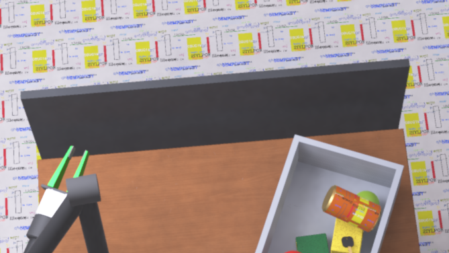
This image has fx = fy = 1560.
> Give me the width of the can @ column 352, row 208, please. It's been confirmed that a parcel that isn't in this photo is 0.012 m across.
About 0.06 m
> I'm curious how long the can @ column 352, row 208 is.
About 0.13 m
